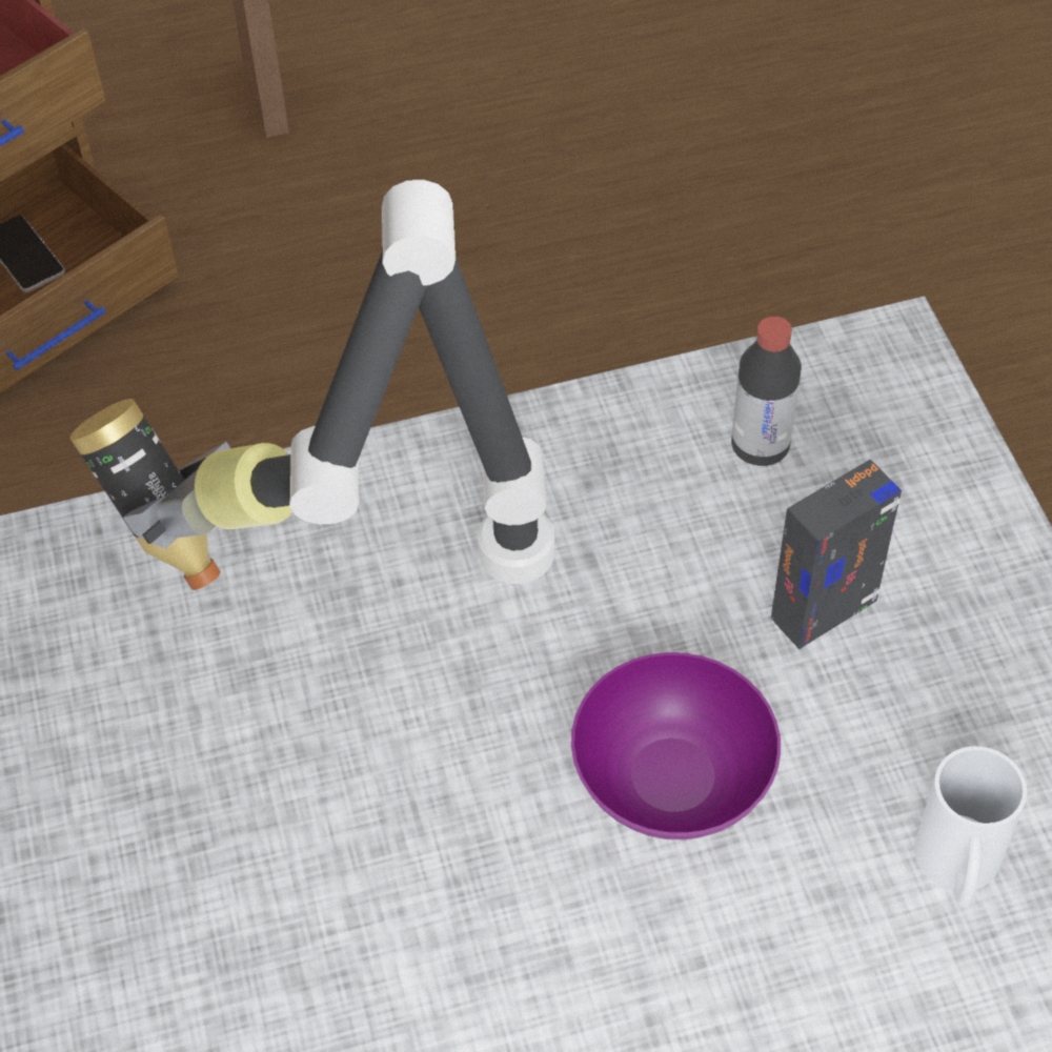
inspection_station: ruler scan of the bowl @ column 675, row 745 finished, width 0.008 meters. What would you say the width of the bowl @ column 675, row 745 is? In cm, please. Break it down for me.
0.008 meters can't be right, so I'll go by the picture.
Distance ≈ 164.4 cm
Edges: (604, 674), (746, 815)
Apparent span = √((746 − 604)² + (815 − 674)²) = 200 px
Focal length ≈ 1990 px
Real span = distance × apparent span ÷ focal length = 164.4 × 200 ÷ 1990 = 16.5 cm
